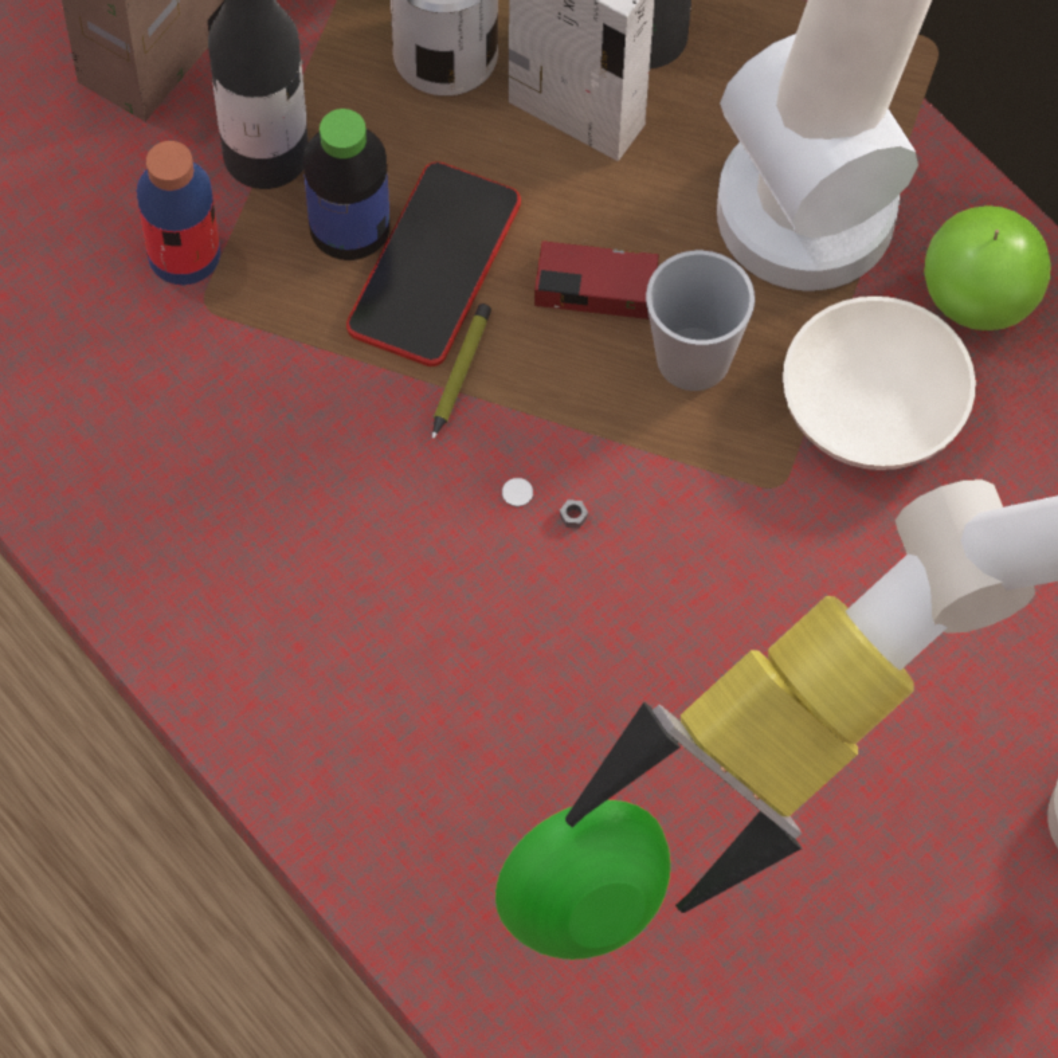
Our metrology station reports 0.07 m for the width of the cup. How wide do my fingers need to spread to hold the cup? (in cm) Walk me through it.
Real span ~ 7.0 cm, as given
No estimate is needed, so the answer is 7.0 cm.
